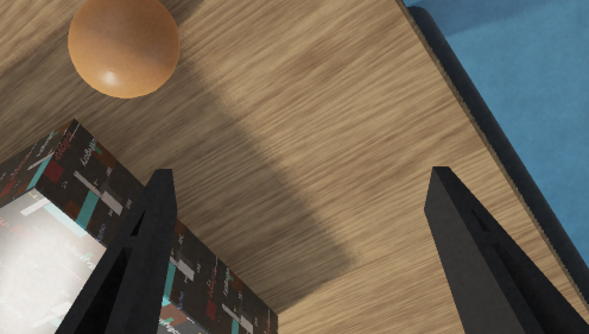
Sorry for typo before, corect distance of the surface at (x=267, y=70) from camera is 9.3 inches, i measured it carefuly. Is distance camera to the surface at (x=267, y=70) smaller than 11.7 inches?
Yes
